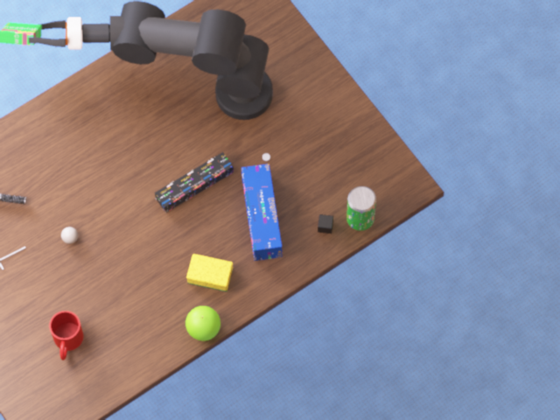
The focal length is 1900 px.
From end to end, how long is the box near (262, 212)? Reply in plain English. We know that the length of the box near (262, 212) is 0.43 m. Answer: The longest visible dimension of the box near (262, 212) is 0.43 m.
